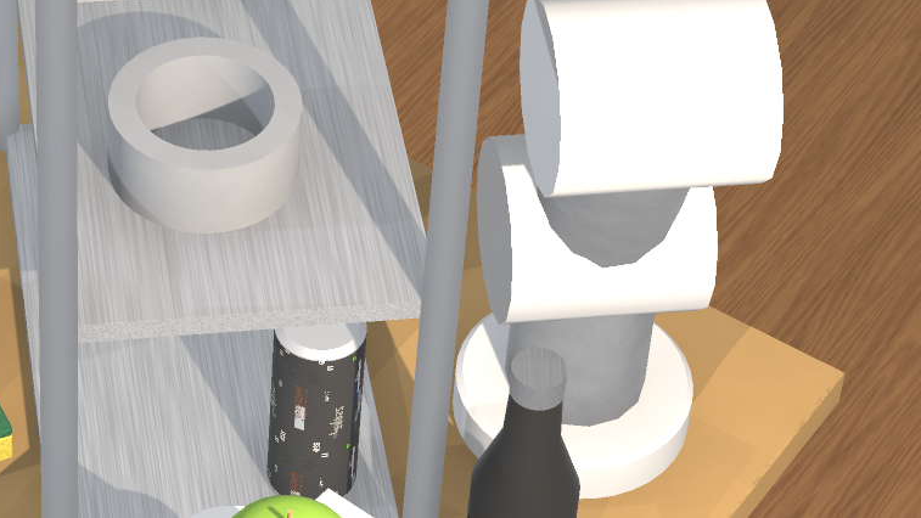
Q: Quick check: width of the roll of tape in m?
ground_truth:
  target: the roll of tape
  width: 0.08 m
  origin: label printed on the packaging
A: 0.08 m
